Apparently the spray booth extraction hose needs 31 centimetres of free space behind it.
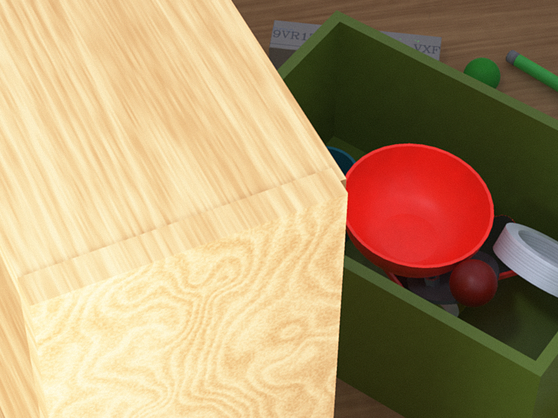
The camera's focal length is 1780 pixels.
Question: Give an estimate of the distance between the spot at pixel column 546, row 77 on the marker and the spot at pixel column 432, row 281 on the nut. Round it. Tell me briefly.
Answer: approx 38 centimetres

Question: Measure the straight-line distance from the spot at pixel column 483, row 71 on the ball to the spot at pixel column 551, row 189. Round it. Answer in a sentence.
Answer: My estimate is 22 centimetres.

